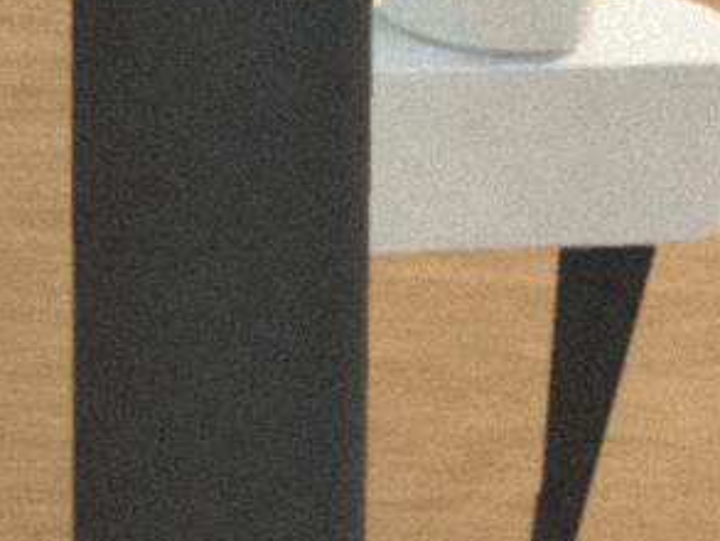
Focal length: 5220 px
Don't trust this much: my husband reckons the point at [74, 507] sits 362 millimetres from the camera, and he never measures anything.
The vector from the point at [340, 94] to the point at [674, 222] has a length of 396 millimetres.
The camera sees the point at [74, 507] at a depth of 848 millimetres.
